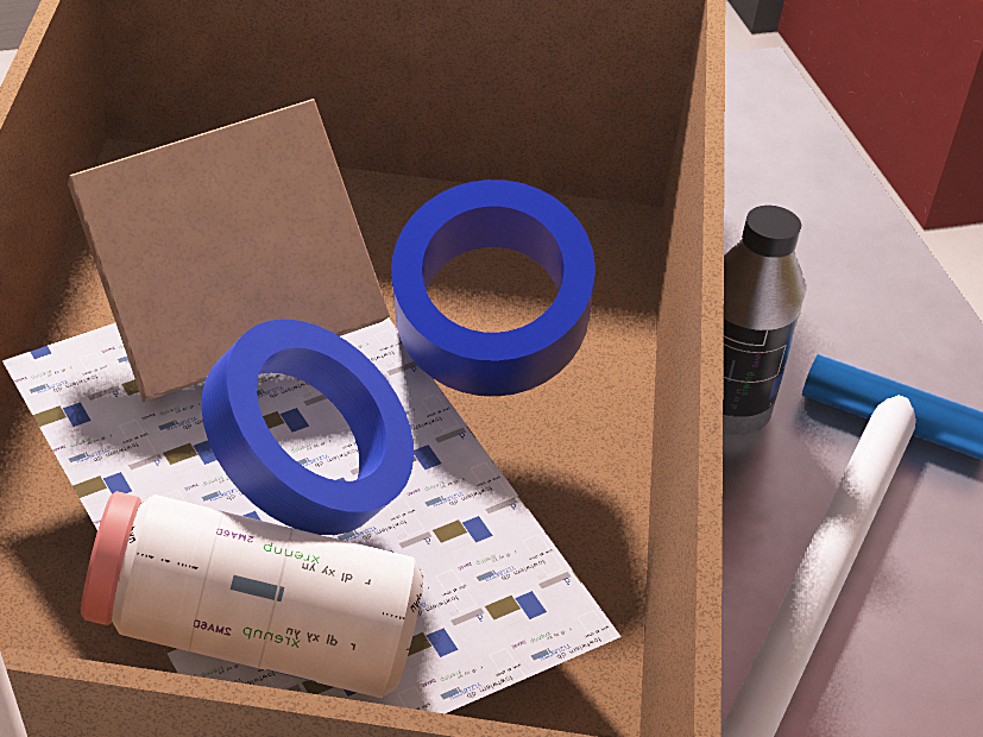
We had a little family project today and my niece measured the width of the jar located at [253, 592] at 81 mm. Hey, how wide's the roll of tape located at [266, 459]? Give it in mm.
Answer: approximately 130 mm
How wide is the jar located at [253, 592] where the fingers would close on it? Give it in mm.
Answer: 81 mm
